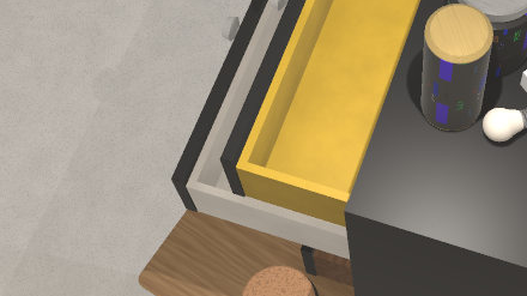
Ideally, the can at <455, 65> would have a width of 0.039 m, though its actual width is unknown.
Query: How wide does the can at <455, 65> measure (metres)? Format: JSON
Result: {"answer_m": 0.051}
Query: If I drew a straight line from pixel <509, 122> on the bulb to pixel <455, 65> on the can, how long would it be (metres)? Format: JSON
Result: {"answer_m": 0.112}
